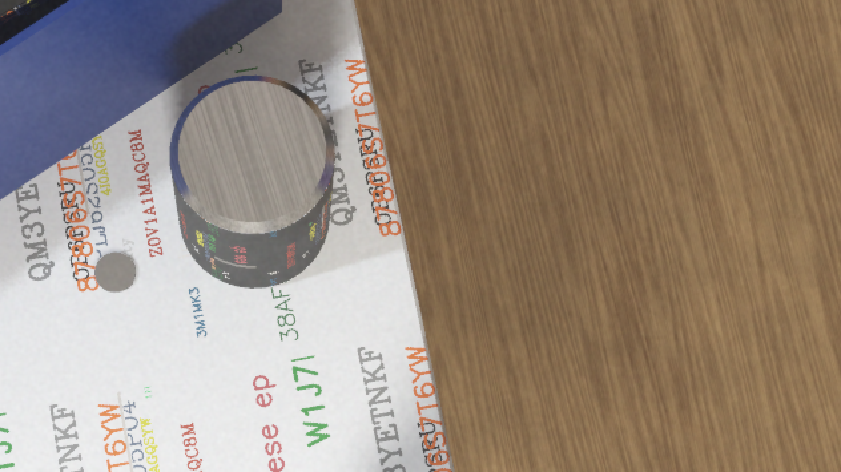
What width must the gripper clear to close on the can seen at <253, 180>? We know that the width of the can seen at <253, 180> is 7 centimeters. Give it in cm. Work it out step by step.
Physical size ≈ 7.0 cm (from the question)
No estimate is needed, so the answer is 7.0 cm.
